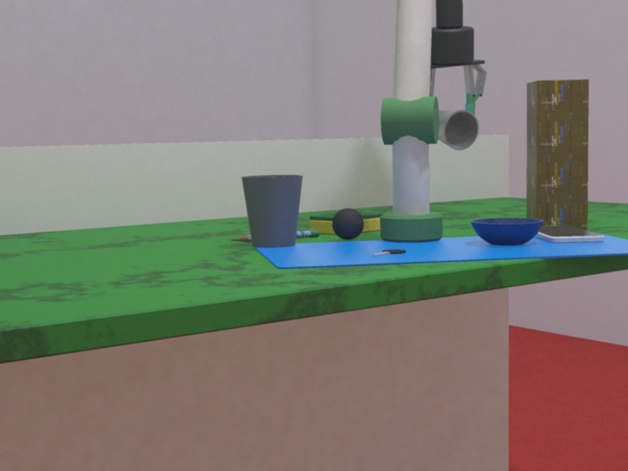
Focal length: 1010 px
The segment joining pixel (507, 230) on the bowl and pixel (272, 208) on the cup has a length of 29 centimetres.
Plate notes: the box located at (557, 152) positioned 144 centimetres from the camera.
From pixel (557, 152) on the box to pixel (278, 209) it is 44 centimetres.
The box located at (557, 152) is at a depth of 144 centimetres.
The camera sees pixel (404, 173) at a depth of 131 centimetres.
